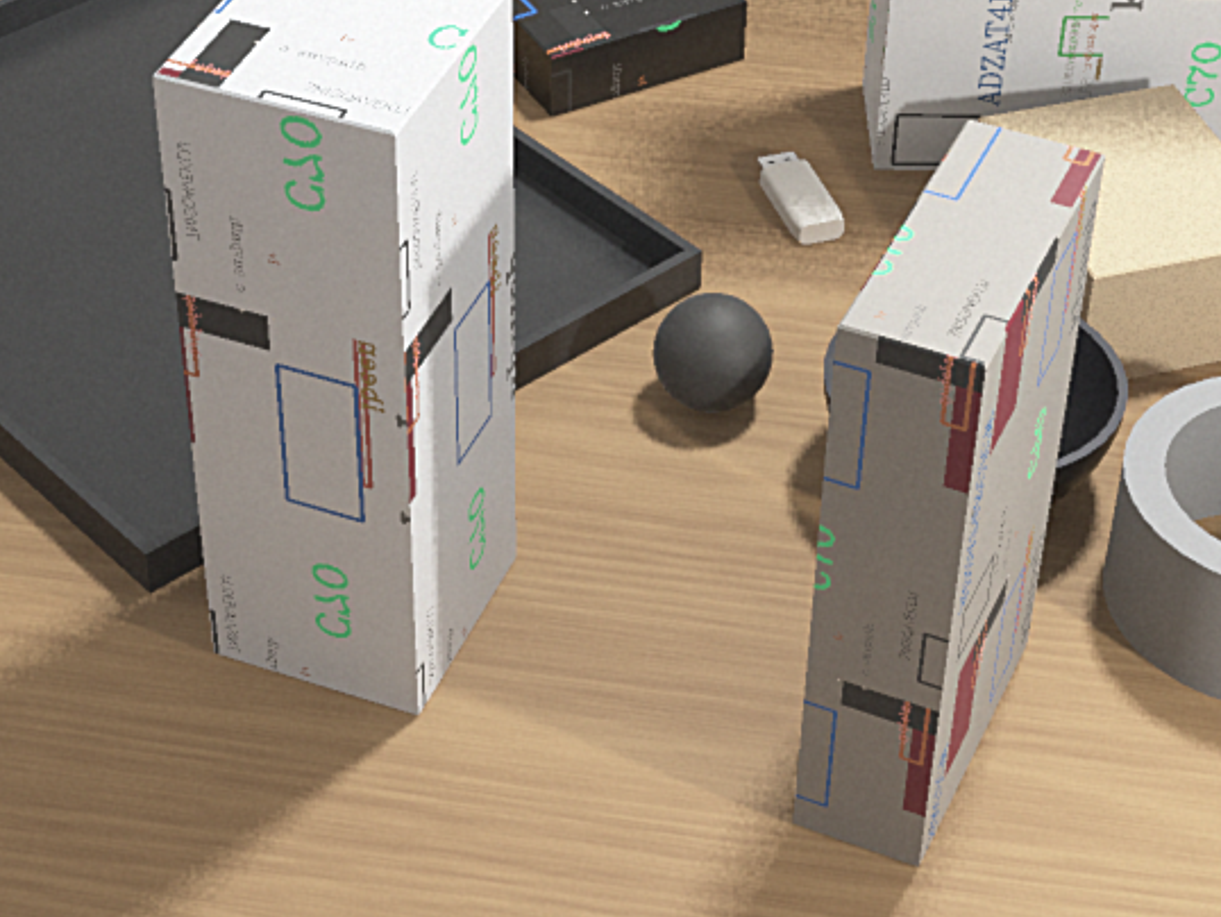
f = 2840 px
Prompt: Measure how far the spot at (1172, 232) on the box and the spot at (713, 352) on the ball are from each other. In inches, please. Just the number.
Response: 6

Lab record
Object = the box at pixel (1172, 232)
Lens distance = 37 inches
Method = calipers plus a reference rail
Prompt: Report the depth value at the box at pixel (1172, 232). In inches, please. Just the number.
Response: 37

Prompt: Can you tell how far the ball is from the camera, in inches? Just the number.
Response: 36

